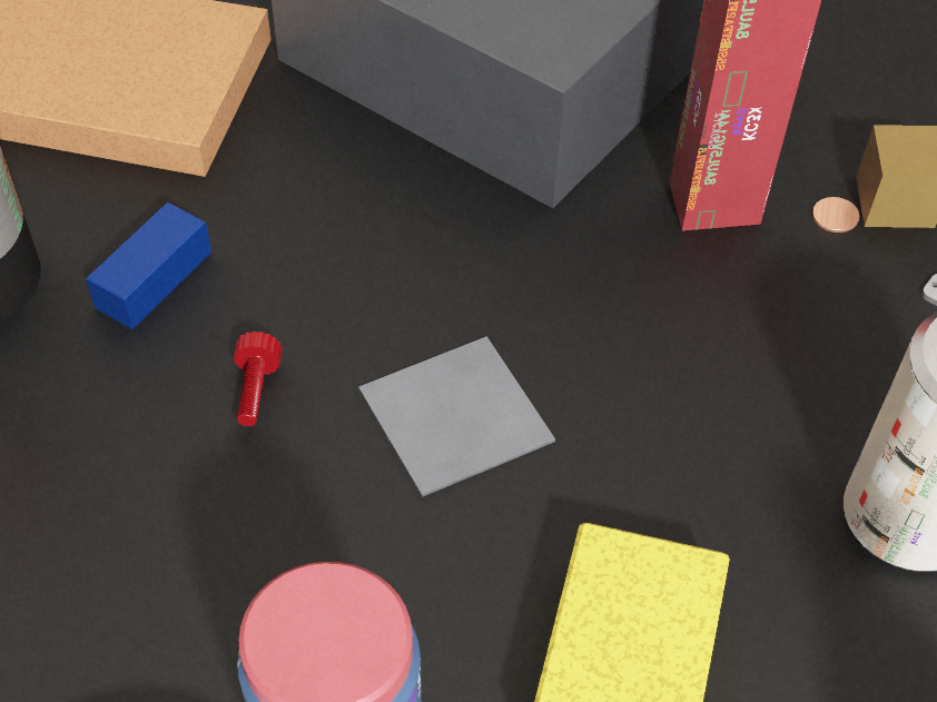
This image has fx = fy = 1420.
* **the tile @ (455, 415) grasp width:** 7.4 cm
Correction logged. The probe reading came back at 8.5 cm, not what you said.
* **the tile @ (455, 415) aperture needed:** 8.5 cm
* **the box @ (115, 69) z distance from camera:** 95.5 cm
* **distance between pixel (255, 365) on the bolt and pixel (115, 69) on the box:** 27.1 cm
